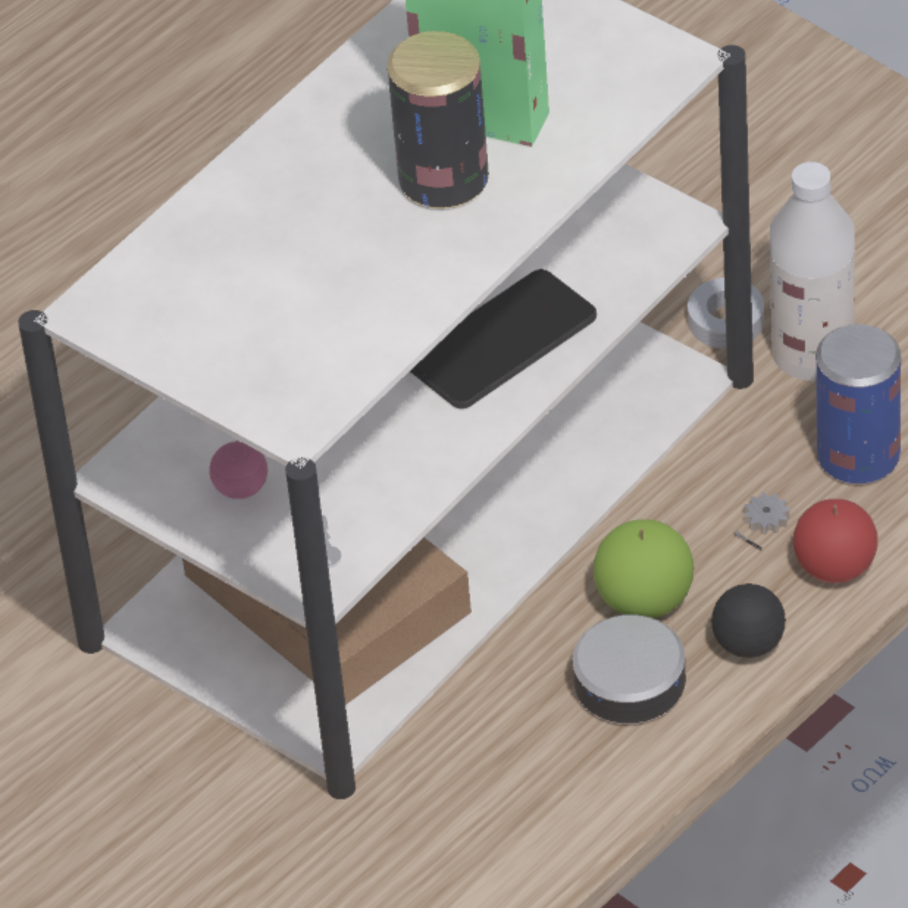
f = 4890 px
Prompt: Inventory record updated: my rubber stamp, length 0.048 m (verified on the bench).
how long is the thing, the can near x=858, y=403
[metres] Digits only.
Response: 0.13

